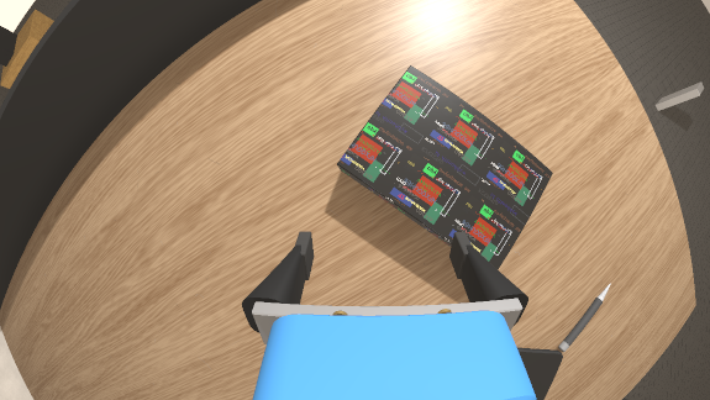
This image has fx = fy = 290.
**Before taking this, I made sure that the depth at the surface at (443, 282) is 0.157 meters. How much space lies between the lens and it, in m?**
0.157 meters

